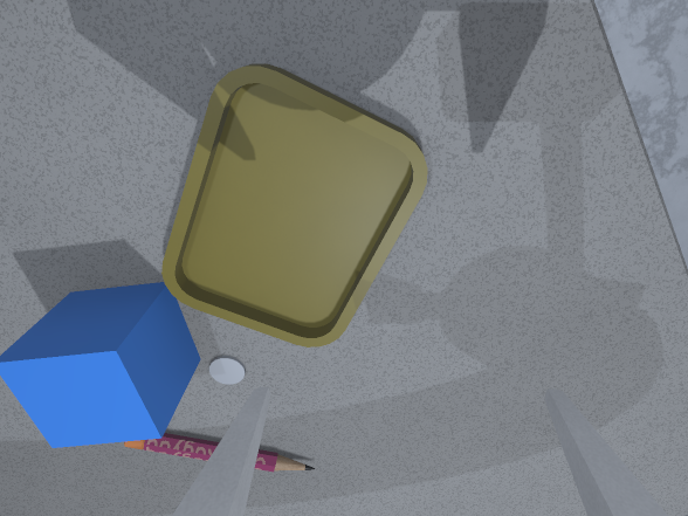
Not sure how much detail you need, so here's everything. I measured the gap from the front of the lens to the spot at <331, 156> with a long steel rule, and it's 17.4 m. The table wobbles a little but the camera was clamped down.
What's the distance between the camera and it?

It looks closer to 17.4 cm, so I'd double-check that 17.4 m.

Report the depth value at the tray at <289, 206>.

18.6 cm

